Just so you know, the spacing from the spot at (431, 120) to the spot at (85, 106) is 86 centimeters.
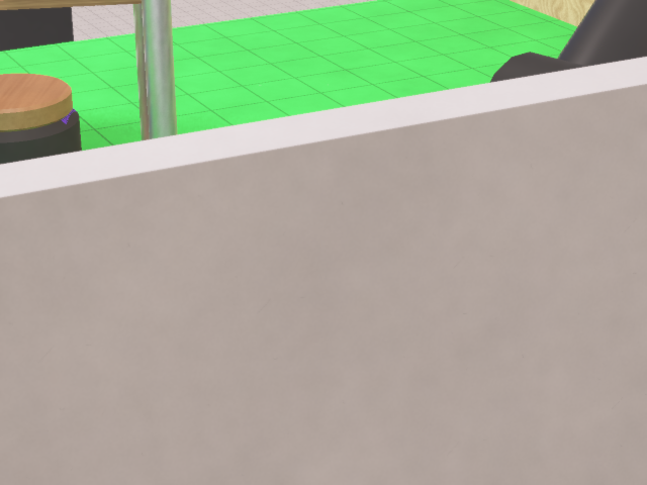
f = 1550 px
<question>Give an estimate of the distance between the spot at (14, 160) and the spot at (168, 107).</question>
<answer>Approximately 11.6 centimeters.</answer>
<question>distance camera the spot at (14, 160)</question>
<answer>Approximately 85.2 centimeters.</answer>
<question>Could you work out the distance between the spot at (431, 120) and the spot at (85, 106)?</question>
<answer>86 centimeters.</answer>
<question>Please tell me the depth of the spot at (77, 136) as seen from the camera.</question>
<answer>Approximately 88.1 centimeters.</answer>
